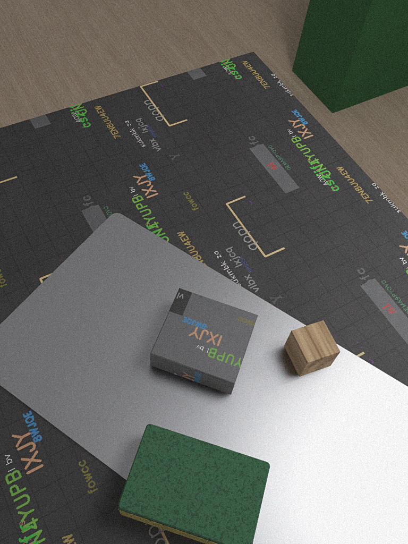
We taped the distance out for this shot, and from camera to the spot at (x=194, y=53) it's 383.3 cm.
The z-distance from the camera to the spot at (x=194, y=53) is 383.3 cm.
